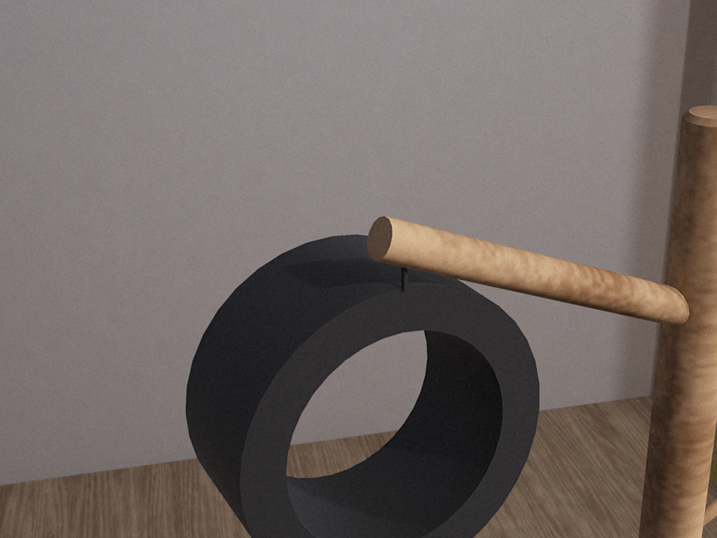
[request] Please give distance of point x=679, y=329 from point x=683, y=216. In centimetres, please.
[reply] 4 cm.
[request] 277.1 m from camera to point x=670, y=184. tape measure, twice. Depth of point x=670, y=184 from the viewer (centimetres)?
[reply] 277.1 m can't be right. It looks like about 277.1 cm.
